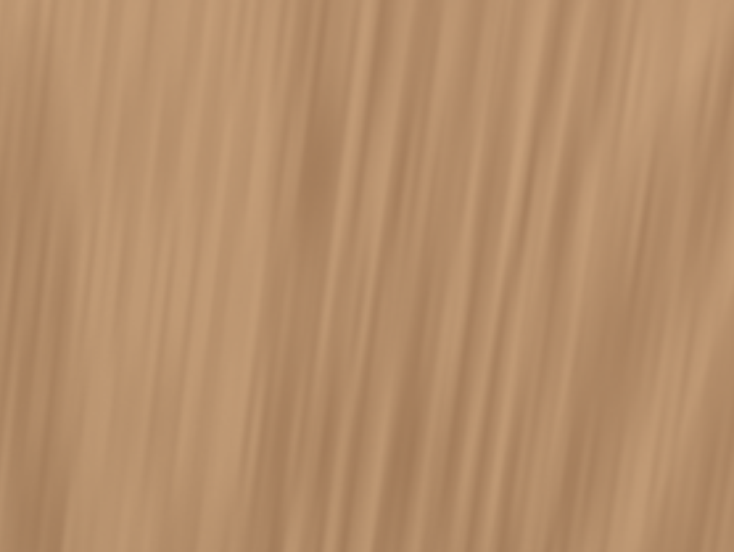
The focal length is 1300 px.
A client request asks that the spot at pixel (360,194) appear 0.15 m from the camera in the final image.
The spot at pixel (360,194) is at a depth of 0.169 m.
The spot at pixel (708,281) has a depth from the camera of 0.172 m.
